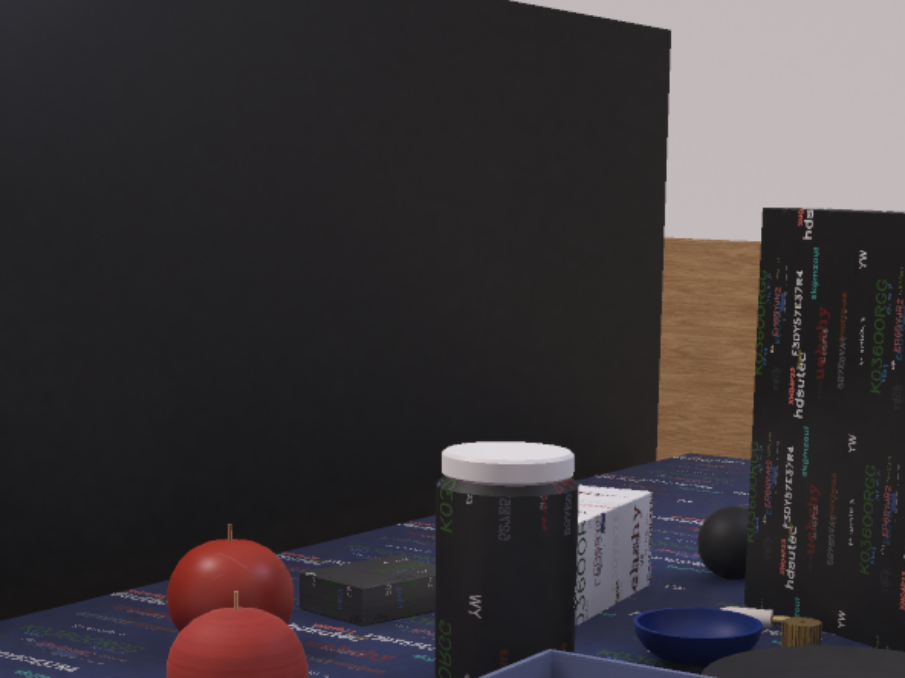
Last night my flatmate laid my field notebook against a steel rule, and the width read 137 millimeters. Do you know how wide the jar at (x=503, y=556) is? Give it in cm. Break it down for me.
Distance from the camera ≈ 103.3 cm
Endpoints: (435, 564), (574, 565)
Size in the image = √((574 − 435)² + (565 − 564)²) = 139 px
Focal length ≈ 1780 px
Real size = distance from the camera × size in the image / focal length = 103.3 × 139 / 1780 = 8.1 cm
